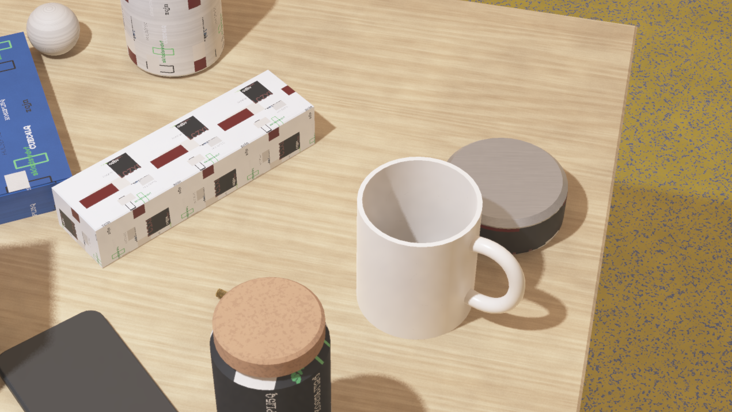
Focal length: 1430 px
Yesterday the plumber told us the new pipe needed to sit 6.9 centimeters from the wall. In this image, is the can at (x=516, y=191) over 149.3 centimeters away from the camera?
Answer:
no
